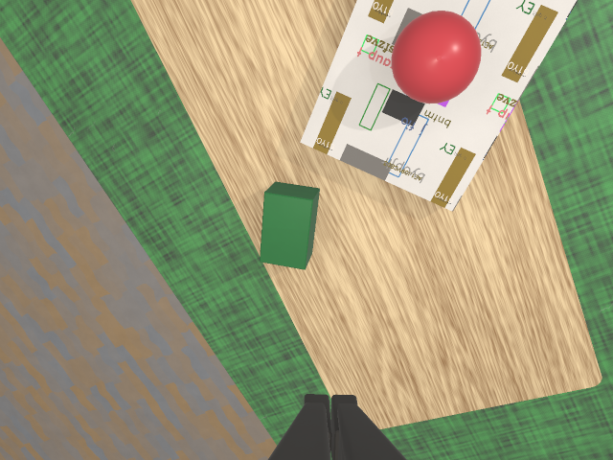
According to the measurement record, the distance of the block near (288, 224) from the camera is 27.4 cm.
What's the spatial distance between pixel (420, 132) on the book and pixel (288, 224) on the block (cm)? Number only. 9.7
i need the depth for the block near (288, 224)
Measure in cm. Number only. 27.4
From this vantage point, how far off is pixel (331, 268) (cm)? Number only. 31.1
